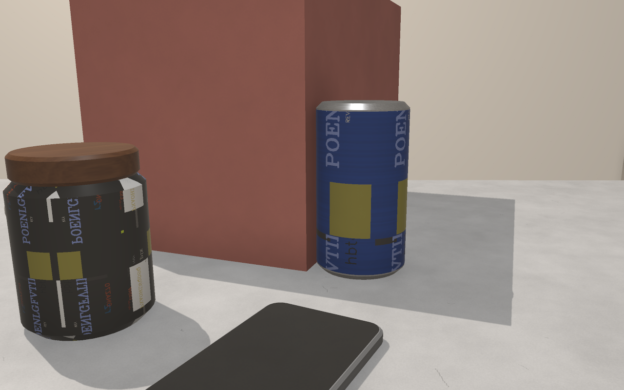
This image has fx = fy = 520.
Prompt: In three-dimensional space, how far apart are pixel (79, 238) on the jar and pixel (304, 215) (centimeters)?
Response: about 15.6 centimetres

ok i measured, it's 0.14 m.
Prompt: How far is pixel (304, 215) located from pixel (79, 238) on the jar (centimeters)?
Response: 14 centimetres

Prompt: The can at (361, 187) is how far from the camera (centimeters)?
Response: about 30.9 centimetres

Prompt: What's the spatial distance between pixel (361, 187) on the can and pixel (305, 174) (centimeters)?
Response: about 3.9 centimetres

